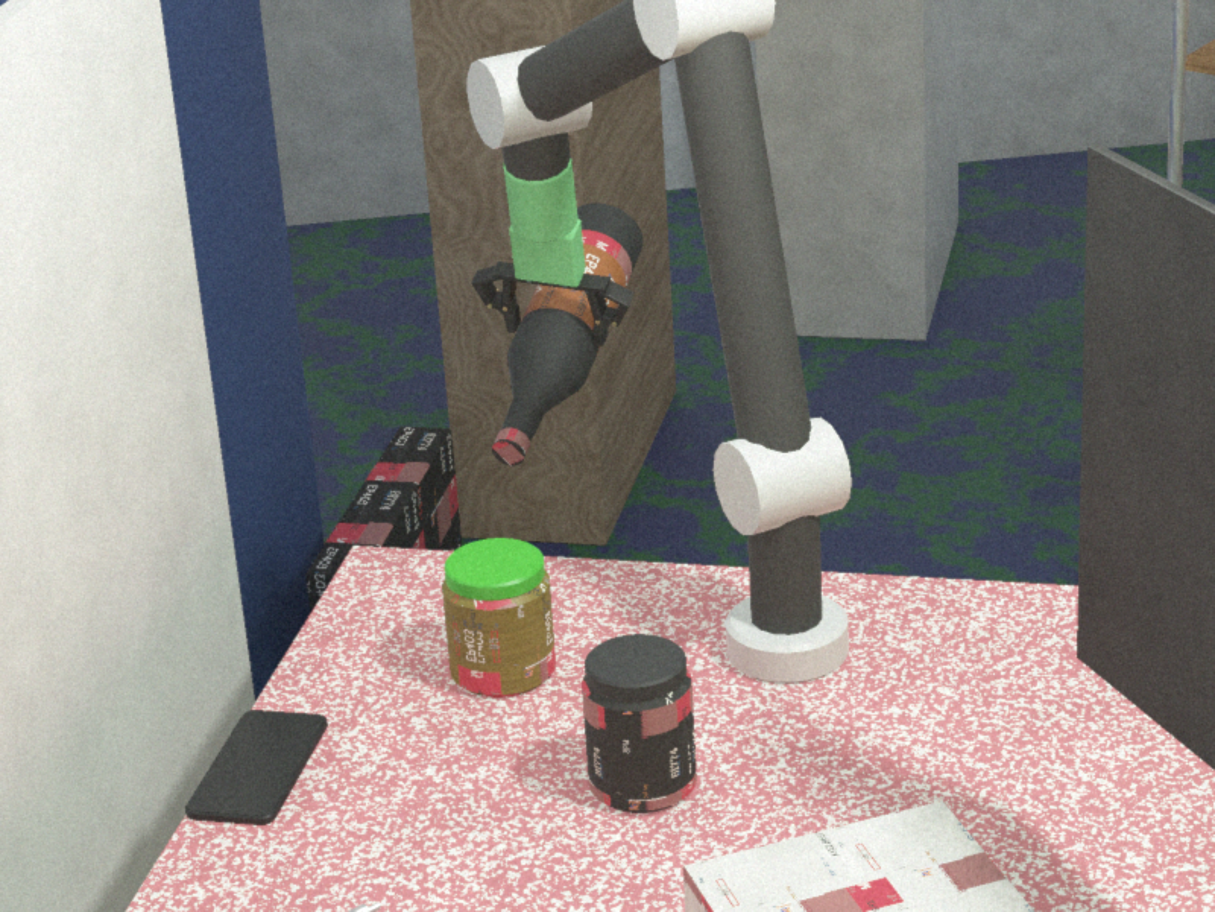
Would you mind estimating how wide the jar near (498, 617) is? 0.09 meters
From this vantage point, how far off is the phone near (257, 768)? 2.08 meters
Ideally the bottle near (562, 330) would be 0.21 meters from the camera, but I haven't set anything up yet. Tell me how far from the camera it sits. 2.44 meters
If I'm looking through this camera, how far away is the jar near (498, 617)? 2.13 meters
